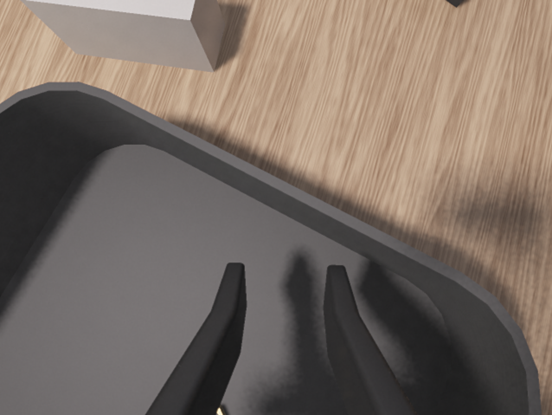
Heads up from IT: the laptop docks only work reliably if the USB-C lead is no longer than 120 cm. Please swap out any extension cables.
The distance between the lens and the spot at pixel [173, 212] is 20.5 cm.
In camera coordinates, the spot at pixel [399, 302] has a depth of 18.8 cm.
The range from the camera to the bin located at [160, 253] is 20.2 cm.
